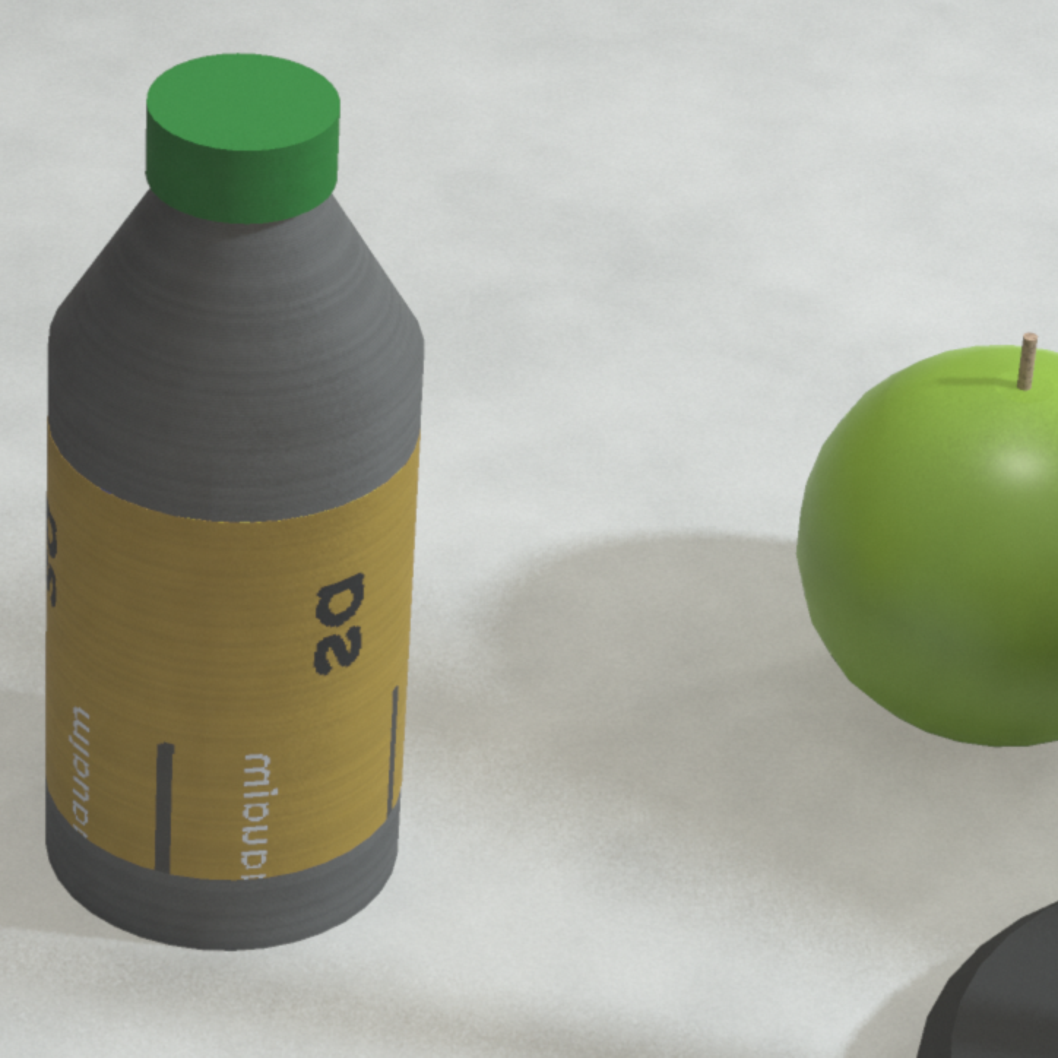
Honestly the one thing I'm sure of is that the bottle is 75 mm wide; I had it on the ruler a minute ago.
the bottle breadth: 75 mm.
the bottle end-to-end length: 193 mm.
